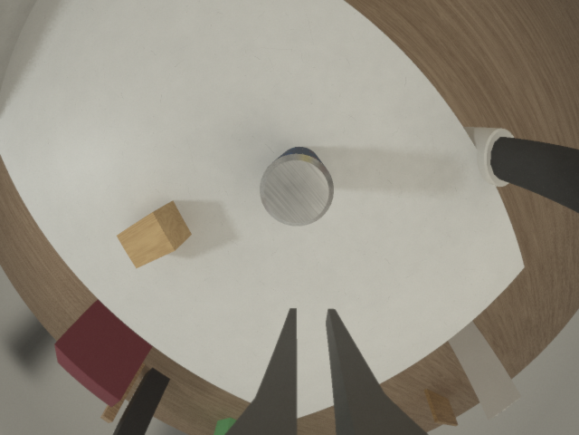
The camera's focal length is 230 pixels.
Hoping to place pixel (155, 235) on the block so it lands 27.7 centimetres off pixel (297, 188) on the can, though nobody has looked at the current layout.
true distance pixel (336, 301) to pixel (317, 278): 5.6 centimetres
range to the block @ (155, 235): 27.1 centimetres
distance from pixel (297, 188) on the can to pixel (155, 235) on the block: 21.7 centimetres
